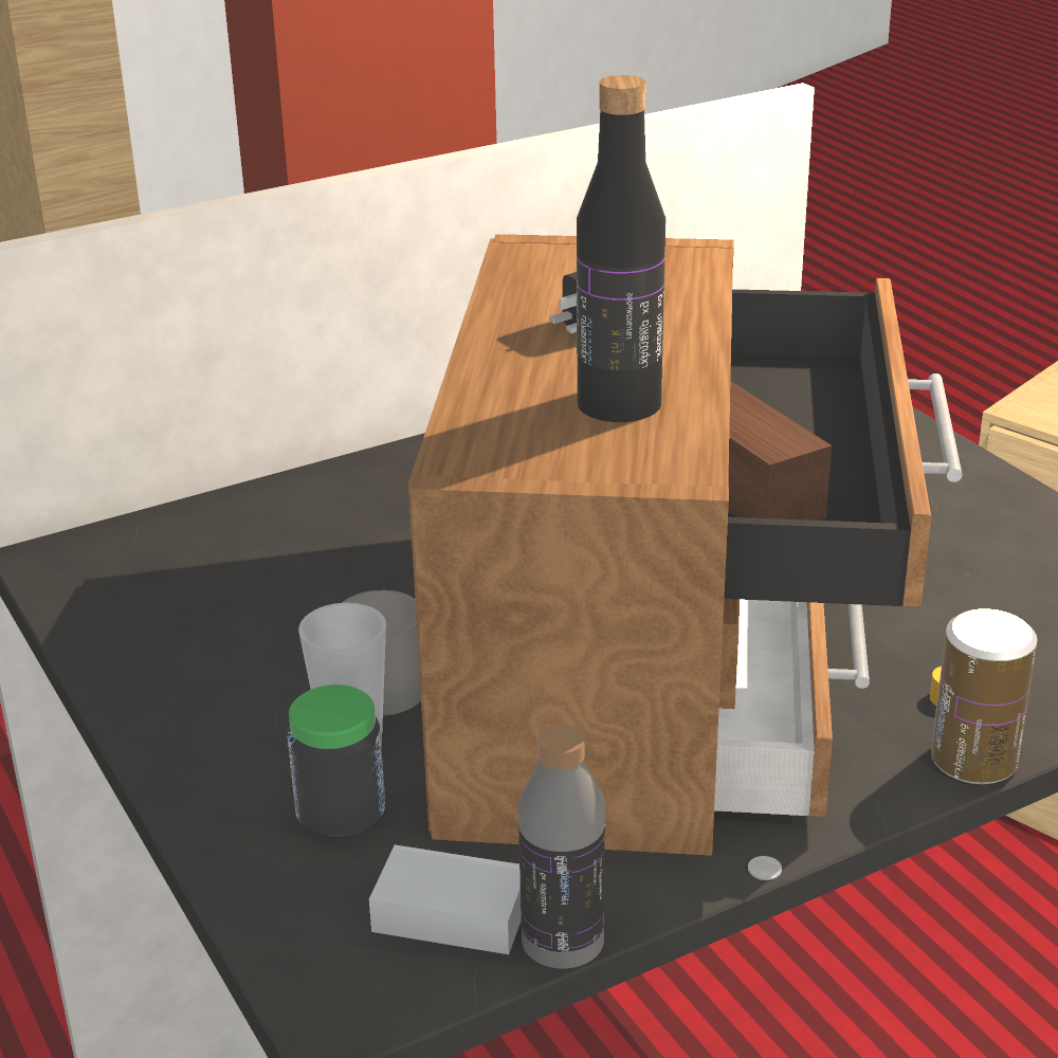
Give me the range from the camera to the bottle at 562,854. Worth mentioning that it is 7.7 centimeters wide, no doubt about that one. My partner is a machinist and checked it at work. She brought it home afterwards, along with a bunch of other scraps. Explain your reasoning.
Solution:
Physical span = 7.7 cm (given)
Edges: (520, 846), (604, 846)
Span in pixels = 604 - 520 = 84 px
Focal length ~ 1780 px
Distance from the camera = focal length * physical span / span in pixels = 1780 * 7.7 / 84 = 163.2 cm
